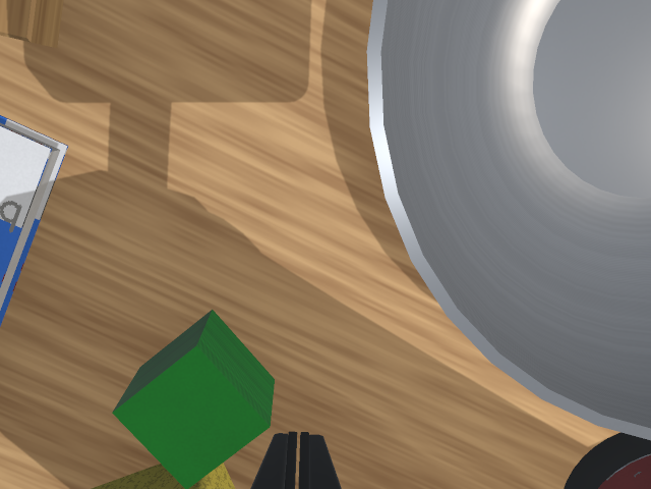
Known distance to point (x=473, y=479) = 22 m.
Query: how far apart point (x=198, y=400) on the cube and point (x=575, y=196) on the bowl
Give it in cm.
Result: 12.7cm.
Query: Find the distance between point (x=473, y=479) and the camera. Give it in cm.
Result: 22 m can't be right. It looks like about 22cm.
